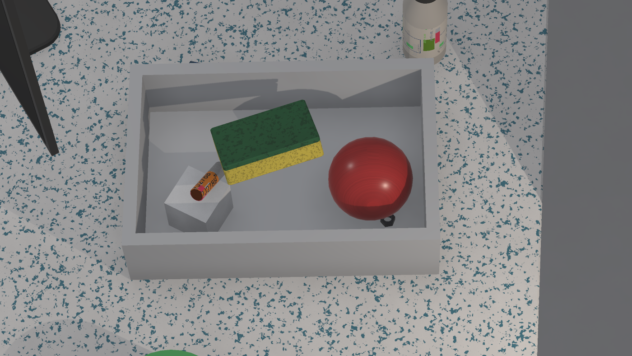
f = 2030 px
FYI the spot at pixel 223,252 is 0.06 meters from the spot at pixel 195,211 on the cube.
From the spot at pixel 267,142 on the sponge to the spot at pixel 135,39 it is 0.26 meters.
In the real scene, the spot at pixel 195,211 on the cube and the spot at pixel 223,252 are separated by 0.06 meters, point to point.
